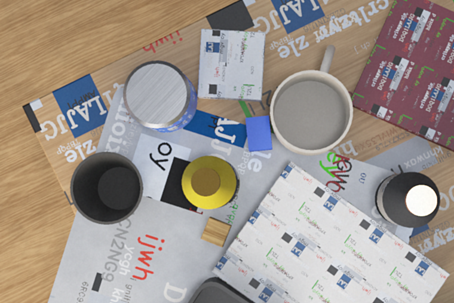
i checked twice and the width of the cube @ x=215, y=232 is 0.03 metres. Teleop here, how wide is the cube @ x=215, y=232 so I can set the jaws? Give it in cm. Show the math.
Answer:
Actual size ~ 3.0 cm (as stated)
So the width is 3.0 cm.
